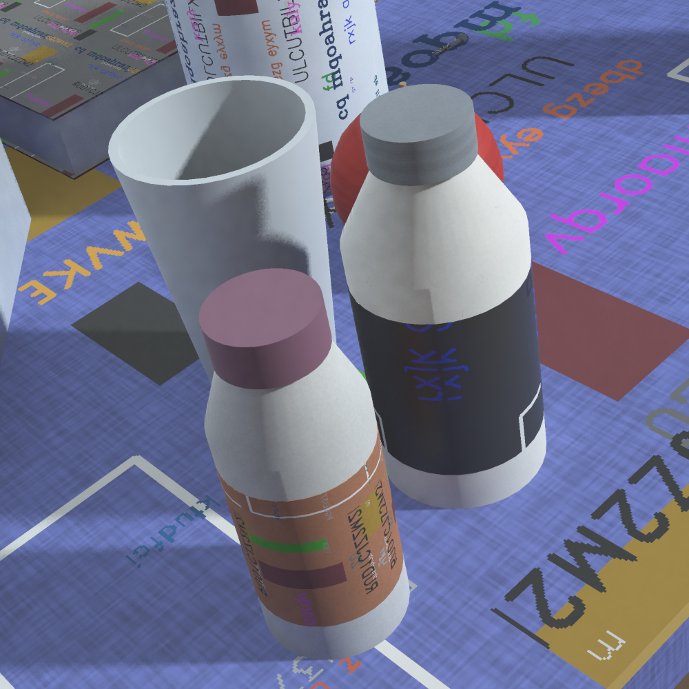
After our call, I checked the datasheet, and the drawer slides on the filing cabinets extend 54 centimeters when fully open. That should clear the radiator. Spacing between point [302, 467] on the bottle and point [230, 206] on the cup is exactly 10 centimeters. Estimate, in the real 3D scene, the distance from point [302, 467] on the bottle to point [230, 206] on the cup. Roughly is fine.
10 centimeters
